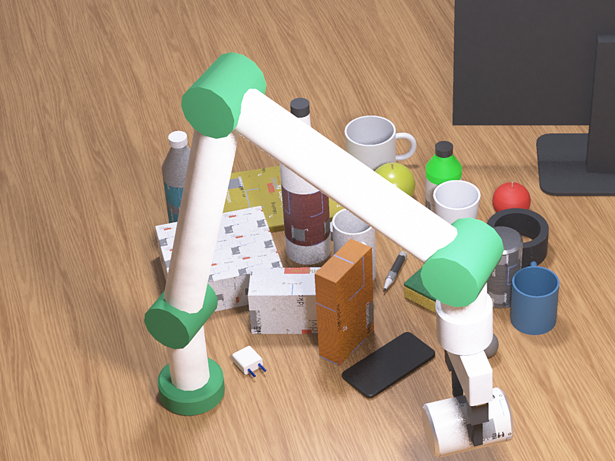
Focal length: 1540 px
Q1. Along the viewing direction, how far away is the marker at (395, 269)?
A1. 8.3 ft.

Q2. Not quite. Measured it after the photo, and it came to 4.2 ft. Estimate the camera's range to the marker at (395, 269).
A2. 4.2 ft.

